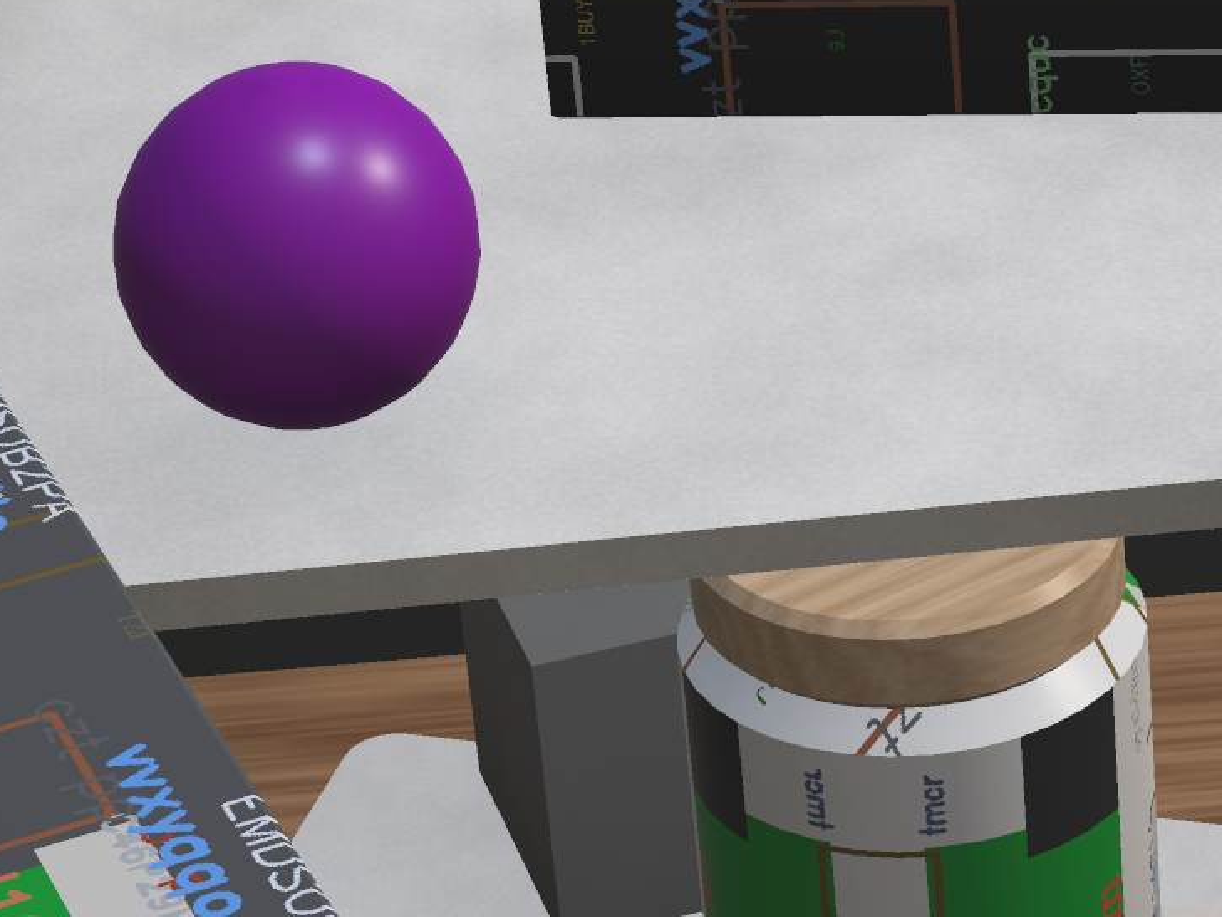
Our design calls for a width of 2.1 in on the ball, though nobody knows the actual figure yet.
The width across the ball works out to 1.8 in.
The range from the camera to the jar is 30.4 in.
